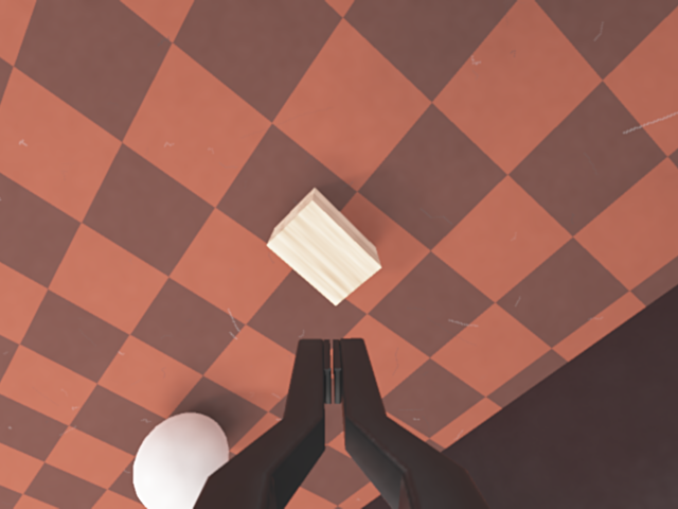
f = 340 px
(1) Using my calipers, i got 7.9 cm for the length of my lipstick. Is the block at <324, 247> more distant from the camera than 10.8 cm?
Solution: Yes.
